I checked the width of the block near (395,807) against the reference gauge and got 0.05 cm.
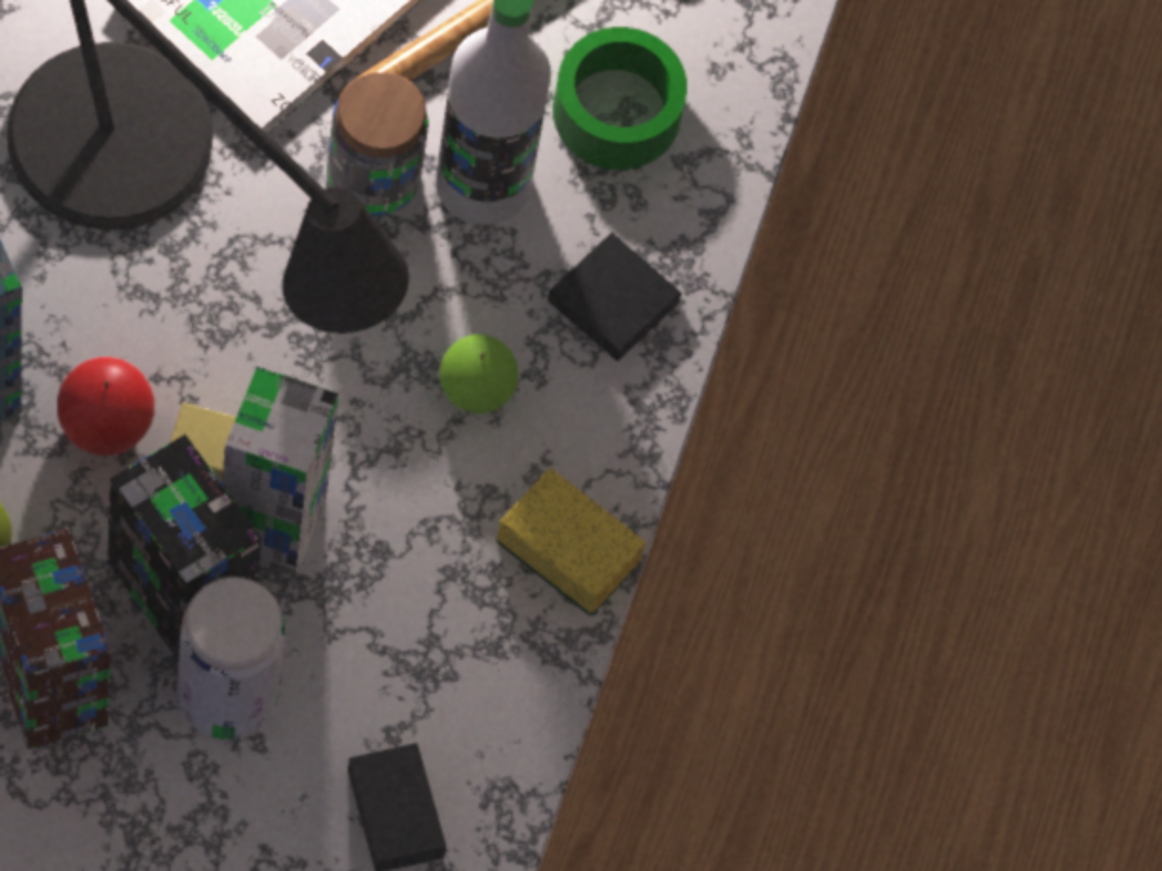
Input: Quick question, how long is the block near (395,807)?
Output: Maybe 0.09 m.
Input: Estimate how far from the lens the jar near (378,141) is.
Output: Roughly 4.6 m.
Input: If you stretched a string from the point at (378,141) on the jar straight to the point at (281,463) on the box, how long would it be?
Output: Around 0.33 m.
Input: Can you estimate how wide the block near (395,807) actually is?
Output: It looks closer to 0.05 m, so I'd double-check that 0.05 cm.
